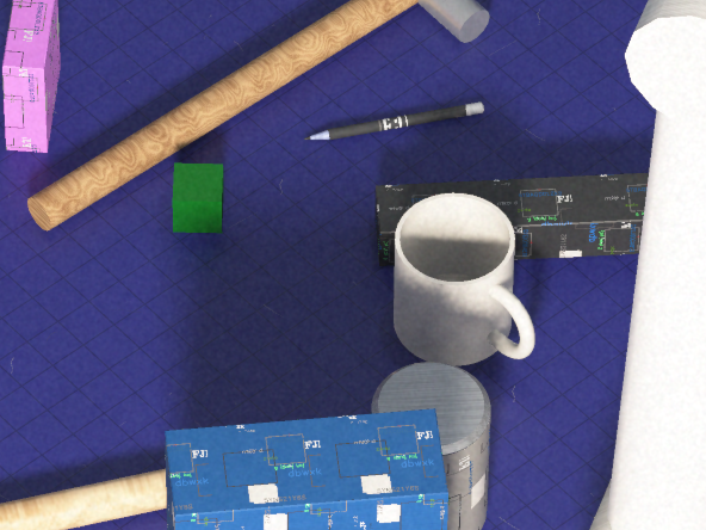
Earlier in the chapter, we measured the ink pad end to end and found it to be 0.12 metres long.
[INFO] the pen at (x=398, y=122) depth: 4.55 metres
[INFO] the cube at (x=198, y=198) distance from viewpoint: 4.47 metres
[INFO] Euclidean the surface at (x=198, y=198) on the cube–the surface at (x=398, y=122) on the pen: 0.16 metres
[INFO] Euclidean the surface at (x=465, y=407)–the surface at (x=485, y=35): 0.42 metres
